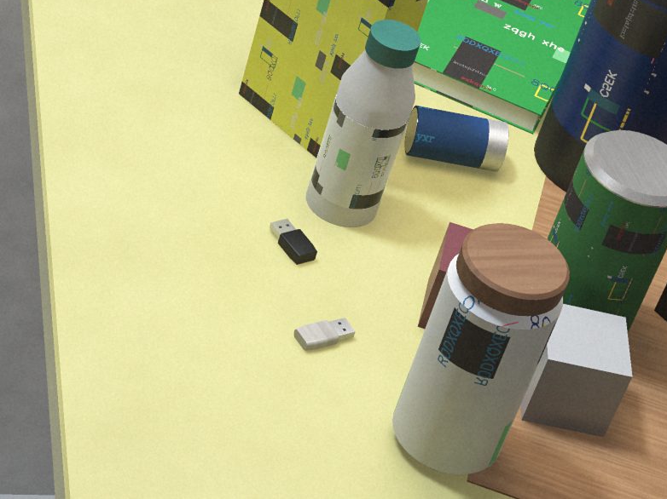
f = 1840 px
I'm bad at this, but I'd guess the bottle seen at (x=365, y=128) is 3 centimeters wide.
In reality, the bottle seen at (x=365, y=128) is 4 centimeters wide.
